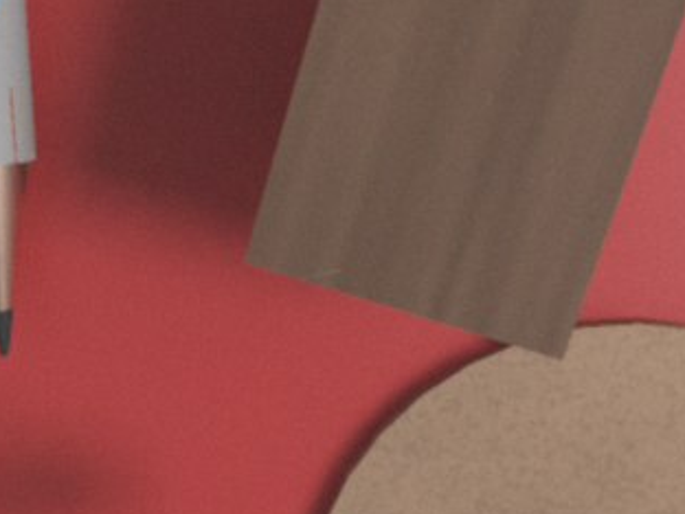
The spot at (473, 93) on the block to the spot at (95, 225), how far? 7 centimeters.
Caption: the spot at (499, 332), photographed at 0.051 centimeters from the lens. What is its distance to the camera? Roughly 12.5 centimeters. The 0.051 centimeters figure must have the wrong number or unit.
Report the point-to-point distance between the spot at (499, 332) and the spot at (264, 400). 5.8 centimeters.
